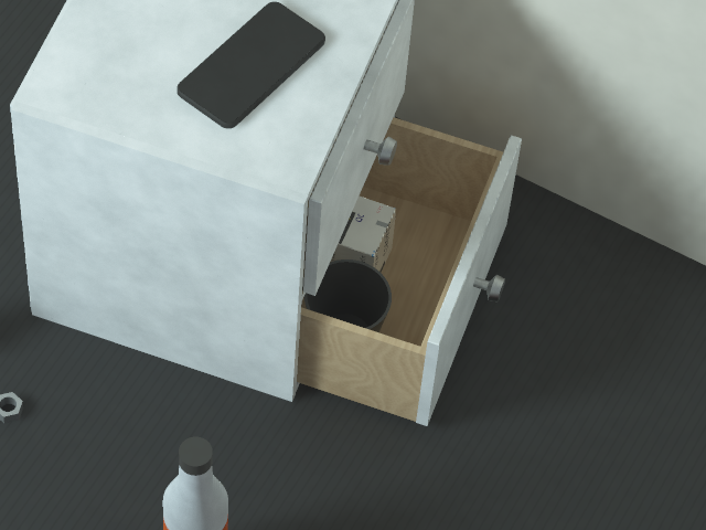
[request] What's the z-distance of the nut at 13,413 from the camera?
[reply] ~2.53 metres.
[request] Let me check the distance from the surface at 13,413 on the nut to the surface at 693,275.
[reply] ~0.72 metres.
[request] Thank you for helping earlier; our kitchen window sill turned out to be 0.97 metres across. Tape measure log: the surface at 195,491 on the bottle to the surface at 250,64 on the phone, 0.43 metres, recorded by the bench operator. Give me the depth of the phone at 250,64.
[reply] ~2.57 metres.
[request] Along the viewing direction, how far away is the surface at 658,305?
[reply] ~2.9 metres.
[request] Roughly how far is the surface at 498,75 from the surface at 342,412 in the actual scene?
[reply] ~0.42 metres.
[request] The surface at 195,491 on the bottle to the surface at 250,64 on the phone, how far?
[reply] 0.43 metres.
